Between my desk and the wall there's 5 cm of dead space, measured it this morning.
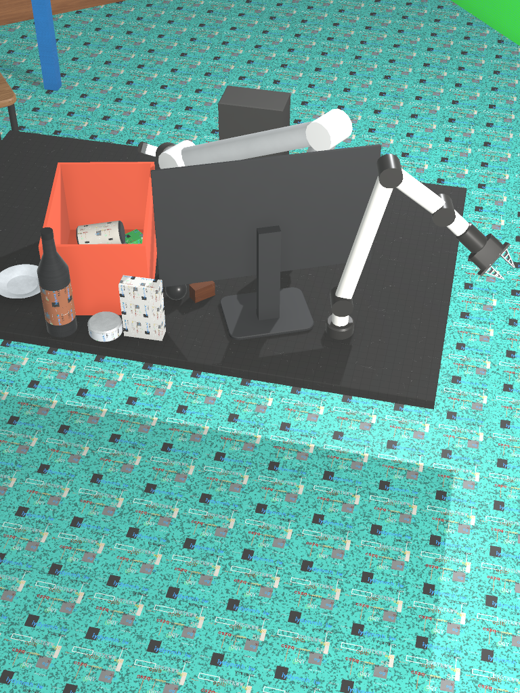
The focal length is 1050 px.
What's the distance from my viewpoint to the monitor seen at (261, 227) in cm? 250
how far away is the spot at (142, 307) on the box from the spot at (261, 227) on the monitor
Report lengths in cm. 35
